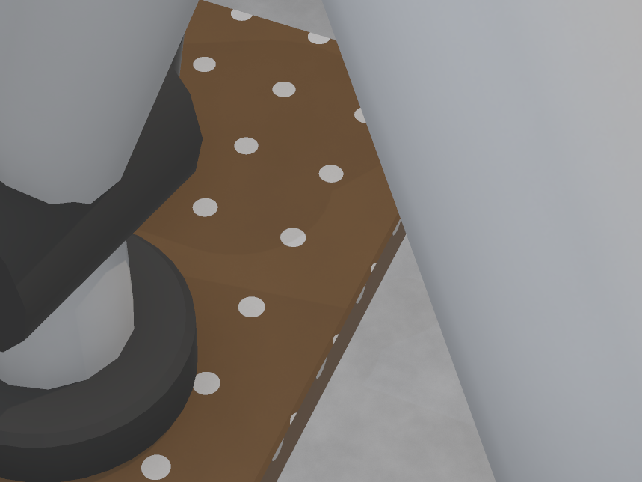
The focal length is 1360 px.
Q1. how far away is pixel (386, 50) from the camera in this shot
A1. 25.2 cm

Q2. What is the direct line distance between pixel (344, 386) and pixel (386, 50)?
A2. 122.8 cm

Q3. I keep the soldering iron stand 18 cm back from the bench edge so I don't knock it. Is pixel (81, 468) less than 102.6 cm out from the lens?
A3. yes

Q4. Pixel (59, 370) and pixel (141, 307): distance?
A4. 5.3 cm

